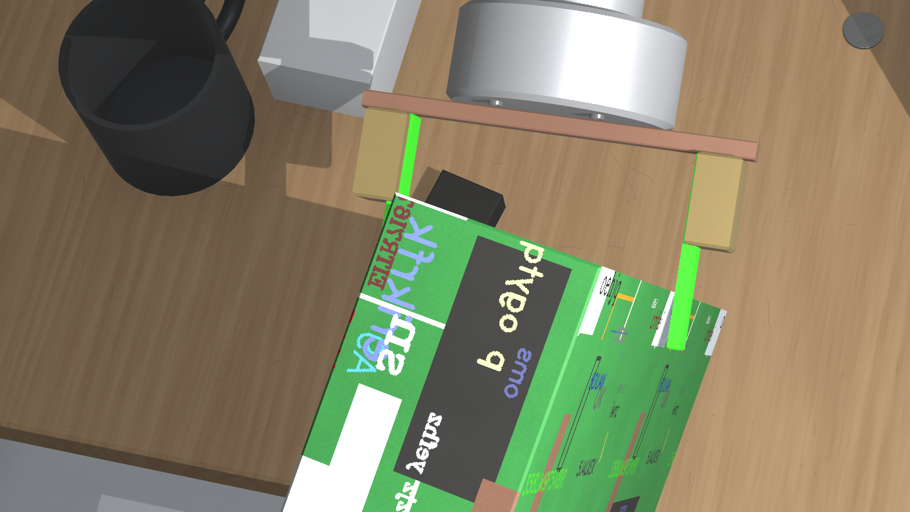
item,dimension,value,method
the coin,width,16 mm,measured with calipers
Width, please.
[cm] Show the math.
Actual size ≈ 1.6 cm (given)
No estimate is needed, so the answer is 1.6 cm.
